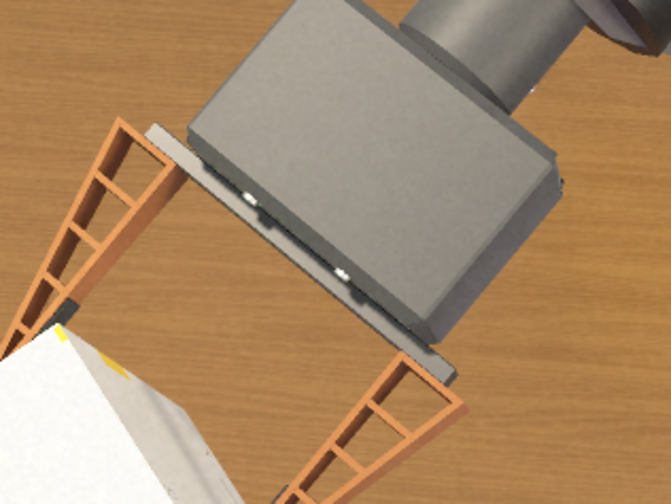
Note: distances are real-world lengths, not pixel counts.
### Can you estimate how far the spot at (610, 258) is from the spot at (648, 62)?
Estimated: 25.5 cm.

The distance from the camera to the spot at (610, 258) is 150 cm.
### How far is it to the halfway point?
Going by the figure you gave, it's 75 cm.

